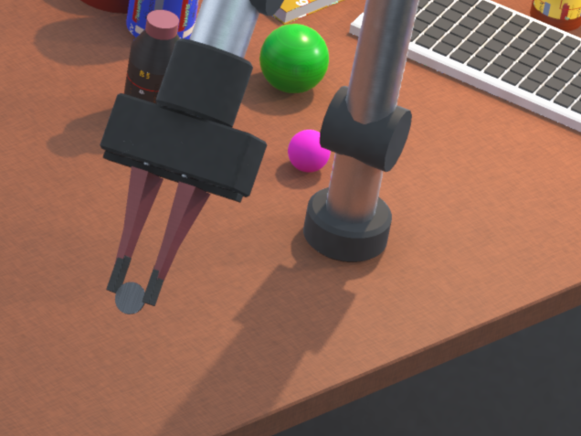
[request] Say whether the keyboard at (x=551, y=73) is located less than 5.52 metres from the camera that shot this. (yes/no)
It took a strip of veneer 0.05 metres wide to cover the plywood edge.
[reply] Yes.
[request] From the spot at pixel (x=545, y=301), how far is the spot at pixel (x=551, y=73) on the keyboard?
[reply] 0.34 metres.
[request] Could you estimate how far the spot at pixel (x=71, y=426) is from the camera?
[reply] 3.5 metres.
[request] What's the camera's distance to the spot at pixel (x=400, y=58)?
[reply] 3.63 metres.
